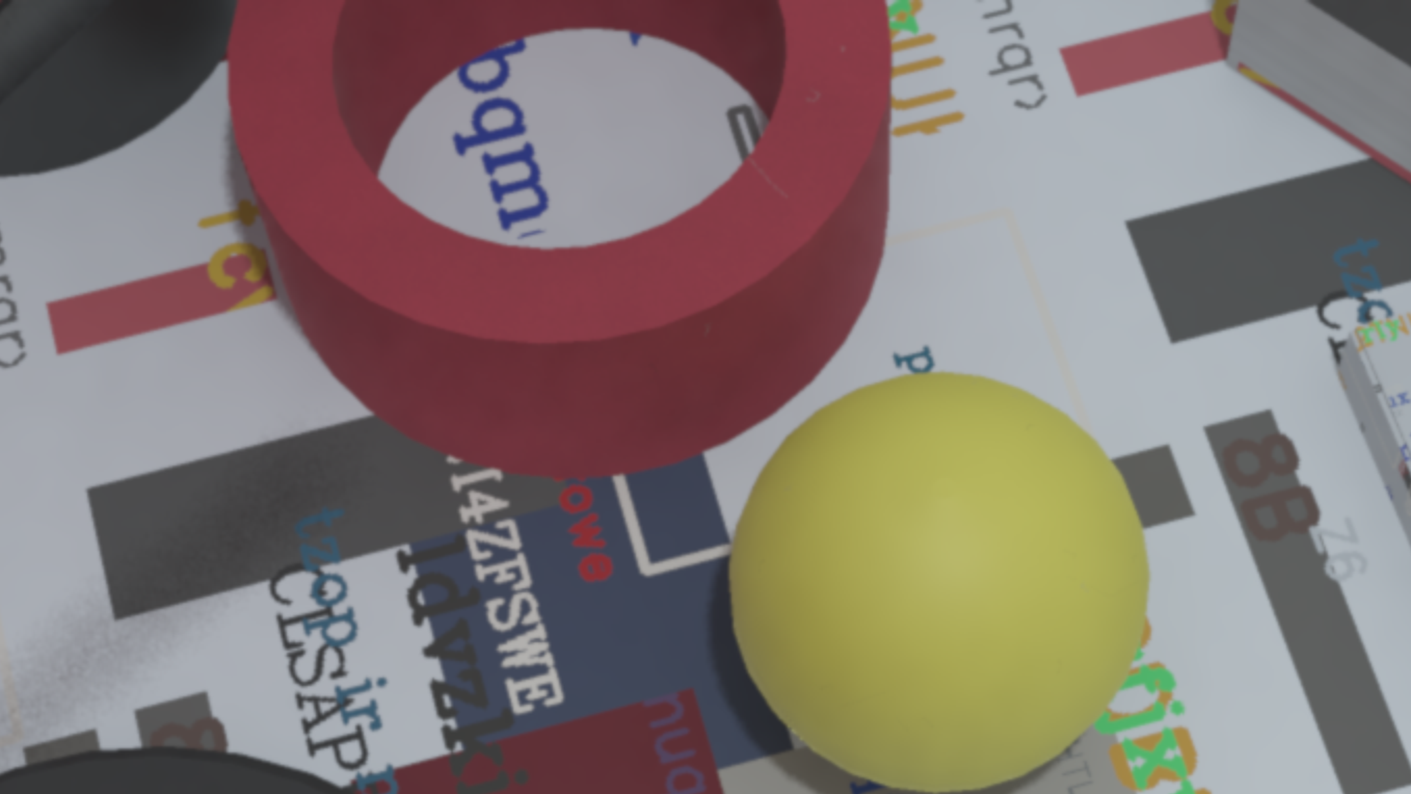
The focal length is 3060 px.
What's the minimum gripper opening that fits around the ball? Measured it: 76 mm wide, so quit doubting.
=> 76 mm.
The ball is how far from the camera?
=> 535 mm.
